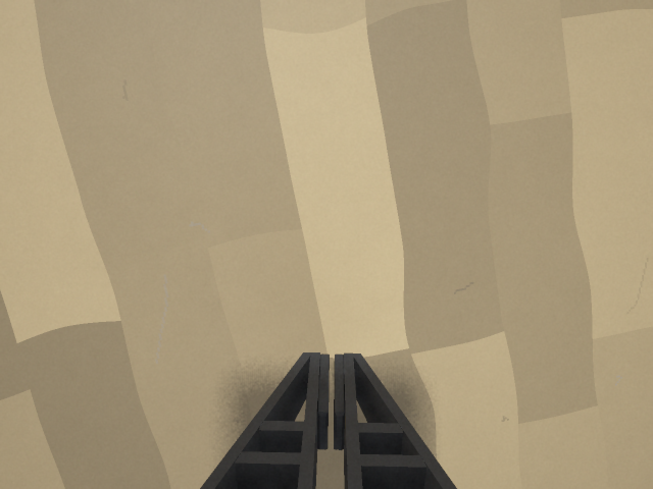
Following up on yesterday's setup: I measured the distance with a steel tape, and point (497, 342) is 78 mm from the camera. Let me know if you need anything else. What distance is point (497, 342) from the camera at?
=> 78 mm
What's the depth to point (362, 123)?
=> 70 mm
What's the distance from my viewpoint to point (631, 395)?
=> 83 mm
